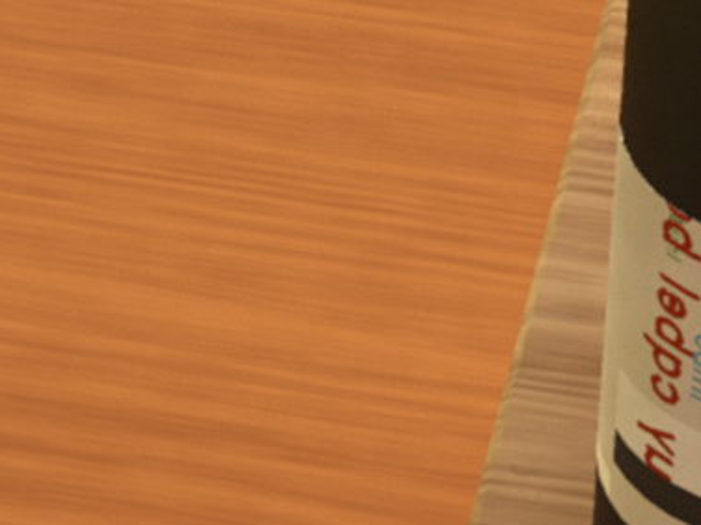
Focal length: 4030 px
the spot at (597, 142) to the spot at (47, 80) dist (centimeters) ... 112
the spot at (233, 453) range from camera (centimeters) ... 173
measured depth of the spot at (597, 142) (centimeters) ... 81
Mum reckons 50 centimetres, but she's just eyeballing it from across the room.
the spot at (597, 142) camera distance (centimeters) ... 81
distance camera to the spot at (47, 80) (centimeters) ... 191
